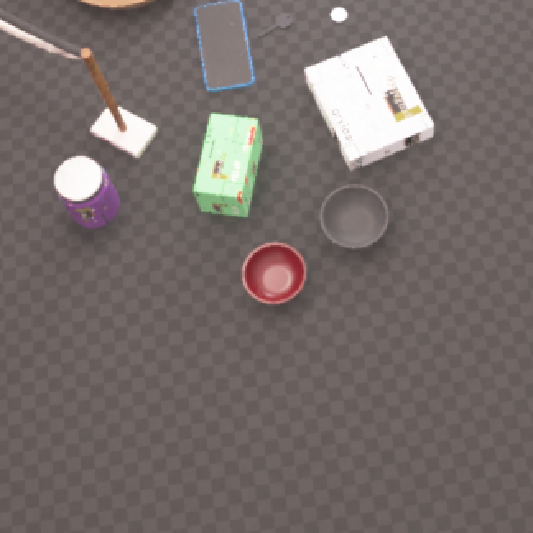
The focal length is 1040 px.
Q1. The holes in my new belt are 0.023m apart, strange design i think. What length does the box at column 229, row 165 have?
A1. about 0.14m

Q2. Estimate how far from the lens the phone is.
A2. about 1.59m

